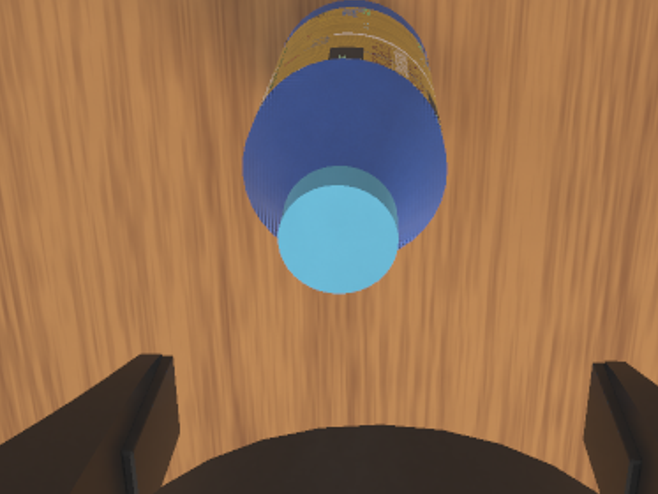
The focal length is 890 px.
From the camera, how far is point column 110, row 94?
36.8cm or so.

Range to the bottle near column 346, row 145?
Somewhere near 23.6cm.

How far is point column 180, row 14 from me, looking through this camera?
That's 35.2cm.

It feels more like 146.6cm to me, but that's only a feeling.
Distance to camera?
Approximately 35.2cm.

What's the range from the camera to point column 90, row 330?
The camera is 42cm from point column 90, row 330.

